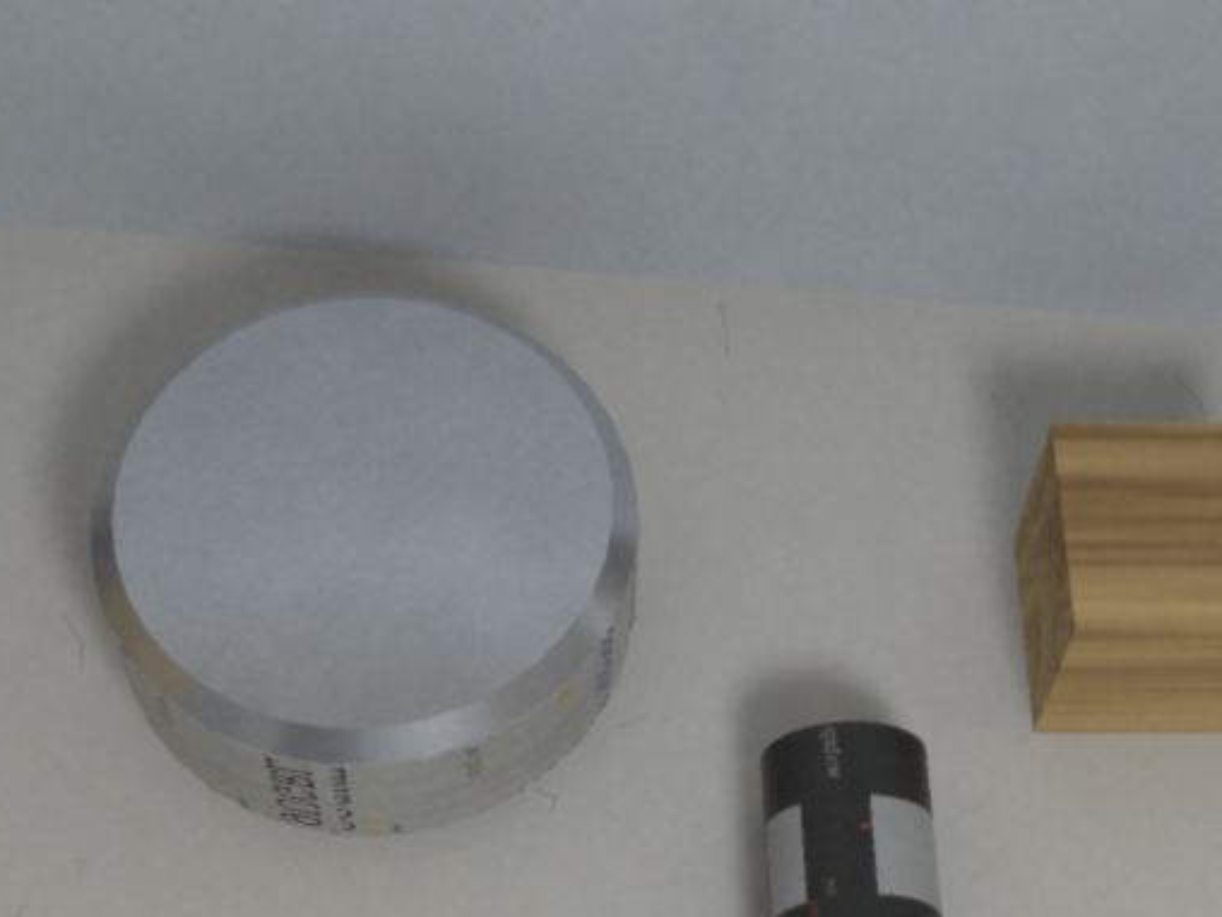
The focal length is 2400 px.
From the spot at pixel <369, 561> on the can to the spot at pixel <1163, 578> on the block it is 121 millimeters.
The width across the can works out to 83 millimeters.
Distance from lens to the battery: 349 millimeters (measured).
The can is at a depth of 365 millimeters.
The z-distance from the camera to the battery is 349 millimeters.
